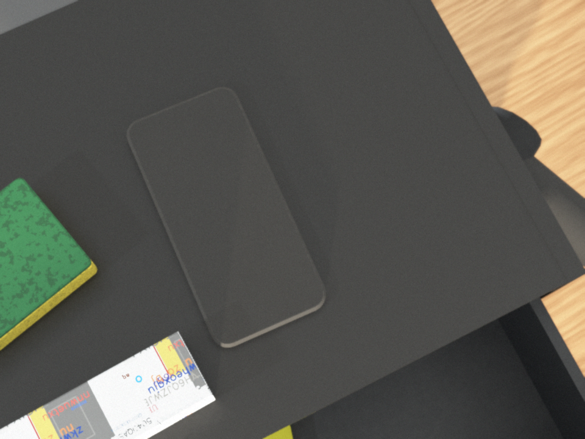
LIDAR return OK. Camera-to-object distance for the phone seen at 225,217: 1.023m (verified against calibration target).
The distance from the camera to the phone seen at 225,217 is 1.023m.
